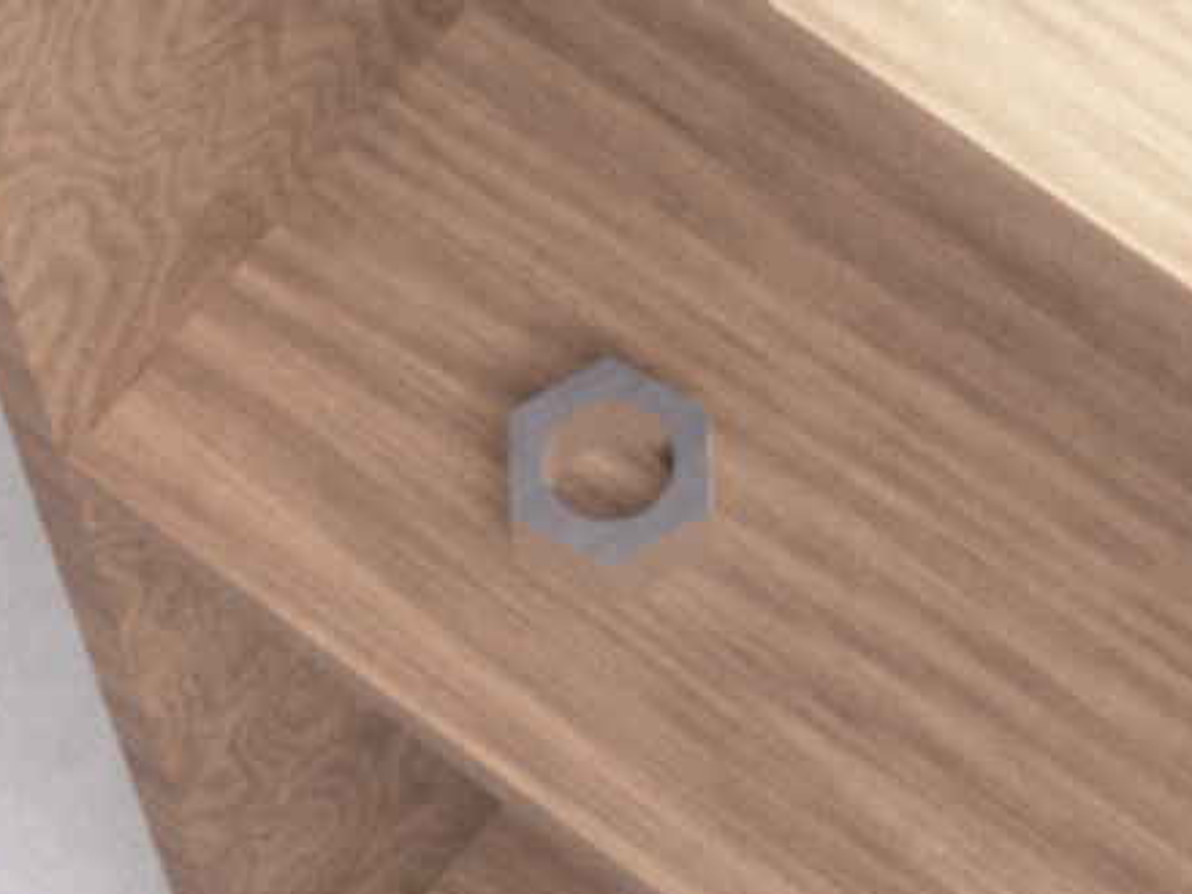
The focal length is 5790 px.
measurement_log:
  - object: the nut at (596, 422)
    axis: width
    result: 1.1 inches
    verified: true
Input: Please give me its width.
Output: From what you told me, 1.1 inches.
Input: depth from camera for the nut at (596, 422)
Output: It's 32.5 inches away.
